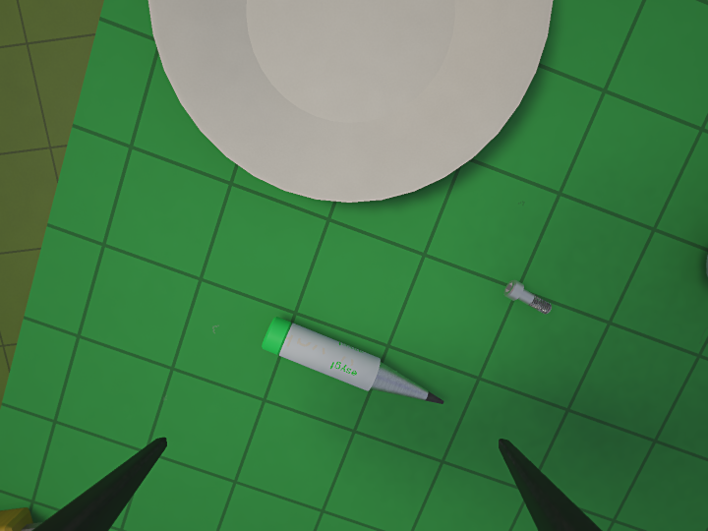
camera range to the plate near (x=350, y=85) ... 20.1 cm.
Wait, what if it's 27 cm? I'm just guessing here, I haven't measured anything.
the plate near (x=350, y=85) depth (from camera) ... 20.1 cm.
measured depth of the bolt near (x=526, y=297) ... 21.3 cm.
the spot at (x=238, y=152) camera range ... 19.1 cm.
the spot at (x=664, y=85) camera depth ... 20.4 cm.
